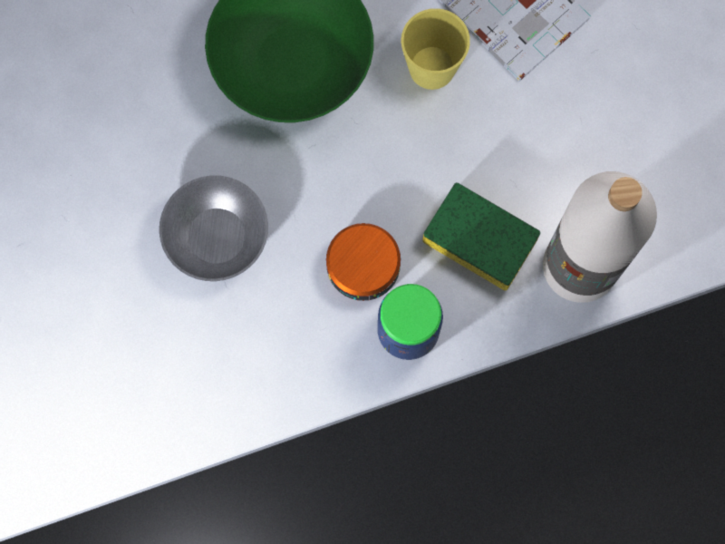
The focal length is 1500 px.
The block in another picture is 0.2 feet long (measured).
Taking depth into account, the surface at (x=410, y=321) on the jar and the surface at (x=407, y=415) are 2.3 feet apart.
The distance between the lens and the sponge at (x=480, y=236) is 5.6 feet.
